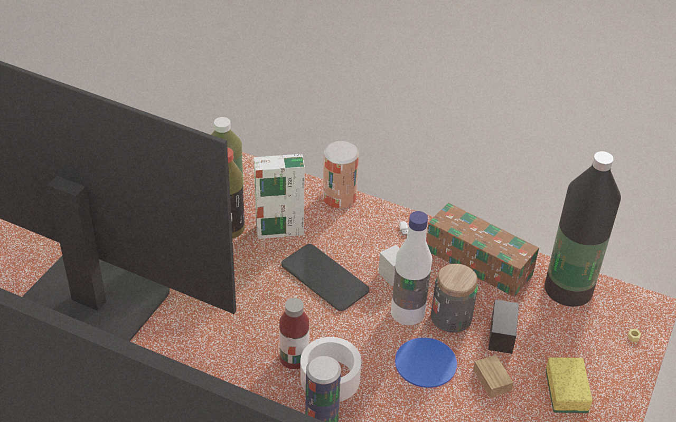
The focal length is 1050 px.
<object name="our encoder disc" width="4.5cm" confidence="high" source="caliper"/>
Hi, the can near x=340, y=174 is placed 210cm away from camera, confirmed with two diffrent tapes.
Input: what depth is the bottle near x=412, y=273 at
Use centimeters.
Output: About 185 centimetres.
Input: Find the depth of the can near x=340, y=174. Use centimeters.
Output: 210 centimetres.
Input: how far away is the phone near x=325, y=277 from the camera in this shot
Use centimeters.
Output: About 202 centimetres.
